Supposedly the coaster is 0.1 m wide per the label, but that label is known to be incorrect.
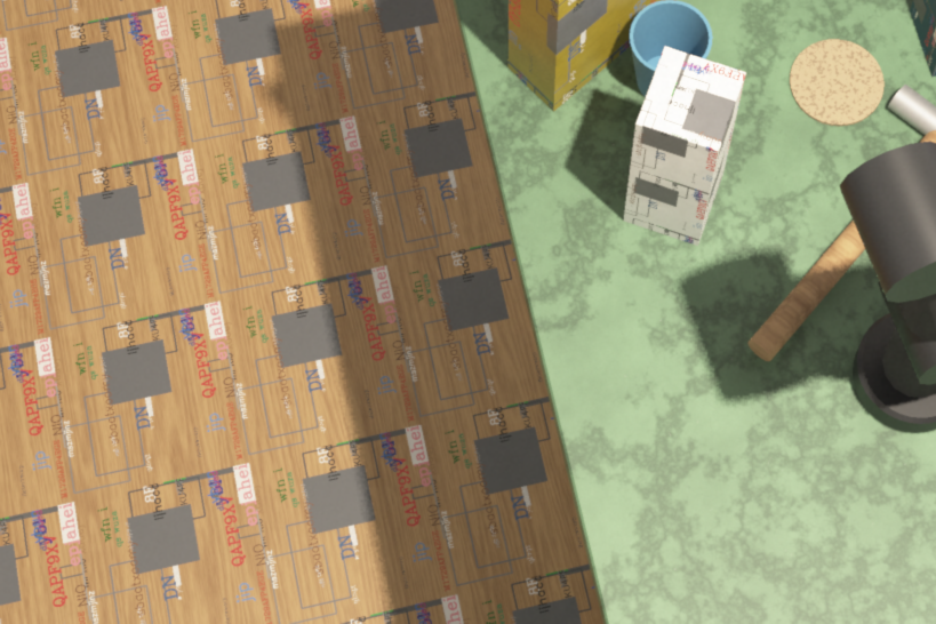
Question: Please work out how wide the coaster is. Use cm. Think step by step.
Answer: Depth ≈ 206.6 cm
Opposite edges: (790, 82), (882, 82)
Span in pixels = 882 − 790 = 92 px
Focal length ≈ 2260 px
Actual span = depth × span in pixels / focal length = 206.6 × 92 / 2260 = 8.4 cm
